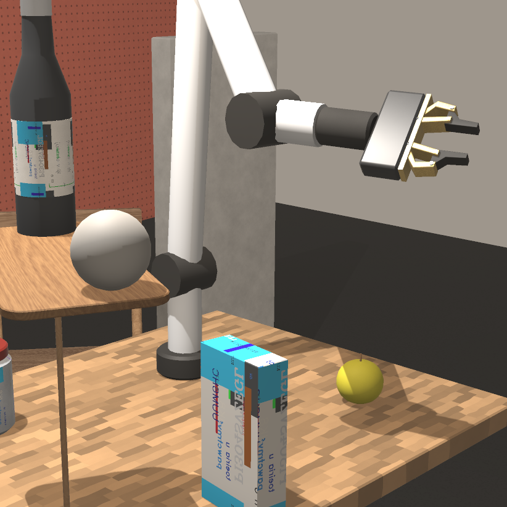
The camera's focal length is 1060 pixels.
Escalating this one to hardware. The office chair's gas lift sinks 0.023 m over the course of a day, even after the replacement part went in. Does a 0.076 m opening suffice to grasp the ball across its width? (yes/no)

yes

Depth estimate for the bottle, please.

Around 1.03 m.

